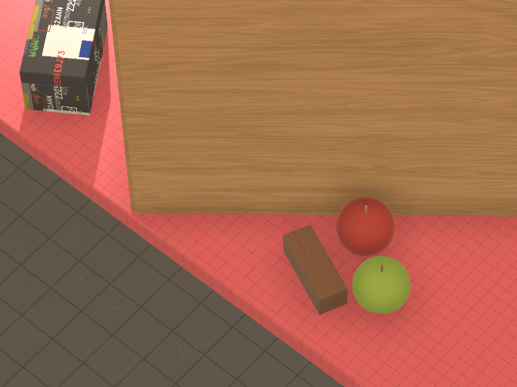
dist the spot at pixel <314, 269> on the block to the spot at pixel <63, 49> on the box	1.2 feet
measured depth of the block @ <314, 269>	8.6 feet
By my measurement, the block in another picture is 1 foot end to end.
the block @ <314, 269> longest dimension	0.3 feet
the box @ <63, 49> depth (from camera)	9 feet
